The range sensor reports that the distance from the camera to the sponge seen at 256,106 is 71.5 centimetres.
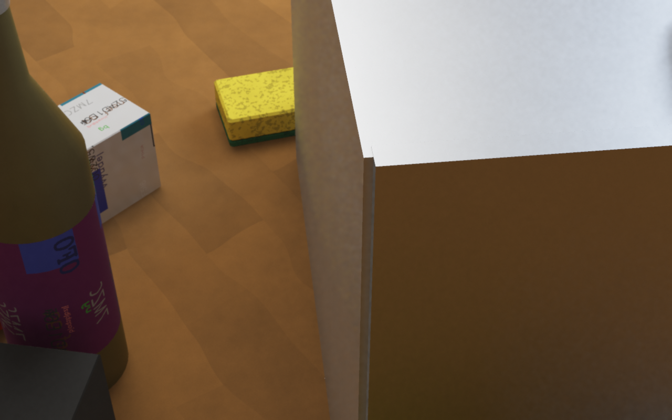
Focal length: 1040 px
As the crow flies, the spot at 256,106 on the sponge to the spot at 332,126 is 32.6 centimetres.
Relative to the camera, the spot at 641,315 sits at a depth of 35.1 centimetres.
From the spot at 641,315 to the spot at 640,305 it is 0.5 centimetres.
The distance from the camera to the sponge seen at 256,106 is 71.5 centimetres.
